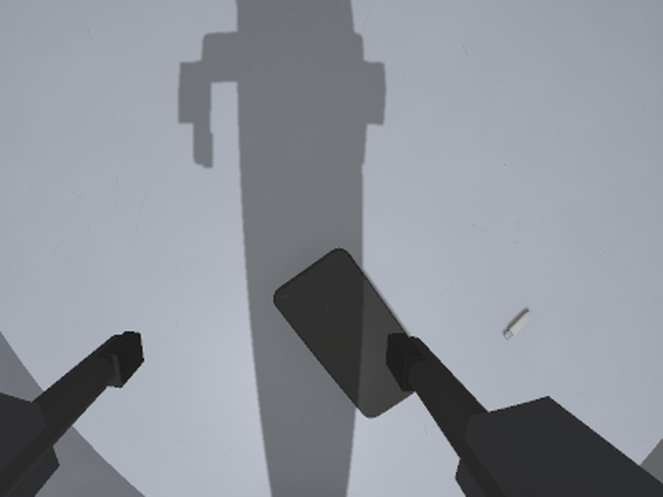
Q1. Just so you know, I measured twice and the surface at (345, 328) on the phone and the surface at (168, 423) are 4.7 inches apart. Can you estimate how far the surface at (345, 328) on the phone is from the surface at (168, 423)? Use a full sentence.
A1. From the surface at (345, 328) on the phone to the surface at (168, 423) it is 4.7 inches.

